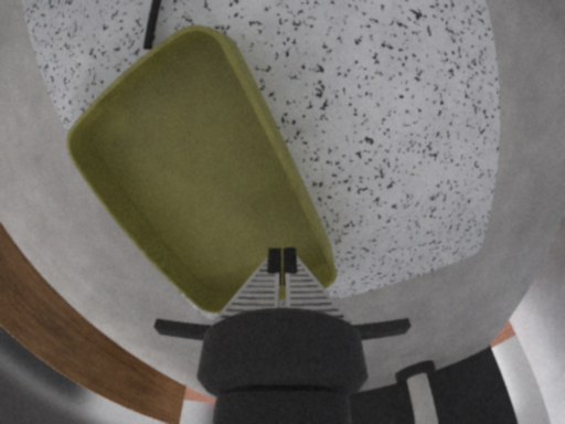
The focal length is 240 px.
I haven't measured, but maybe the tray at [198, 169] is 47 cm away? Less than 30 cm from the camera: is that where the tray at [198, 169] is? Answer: Yes.
